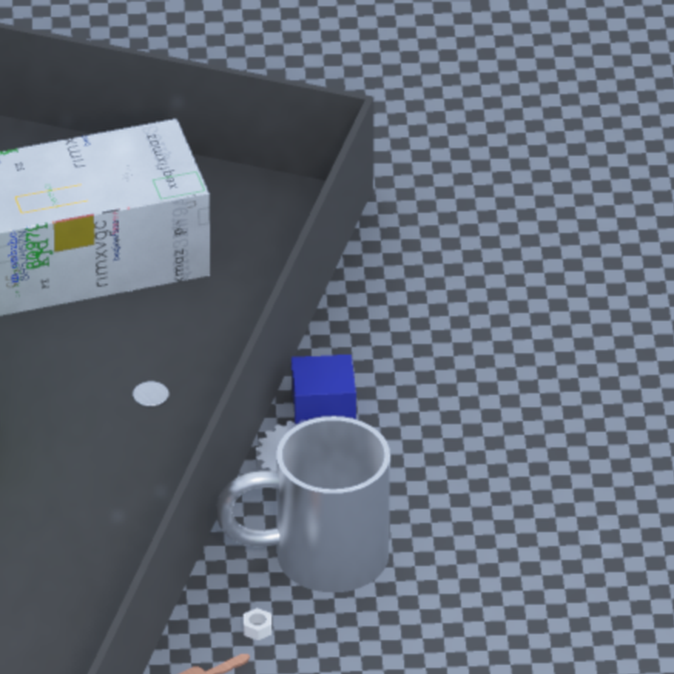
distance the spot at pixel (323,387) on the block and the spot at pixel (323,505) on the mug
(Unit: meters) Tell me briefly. It's about 0.16 m.
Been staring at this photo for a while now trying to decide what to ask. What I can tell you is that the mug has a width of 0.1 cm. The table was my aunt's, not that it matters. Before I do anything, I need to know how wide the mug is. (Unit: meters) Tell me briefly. I think there's been a mix-up: it looks like 0.1 m, not 0.1 cm.
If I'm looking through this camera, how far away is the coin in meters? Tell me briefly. Somewhere near 4.09 m.
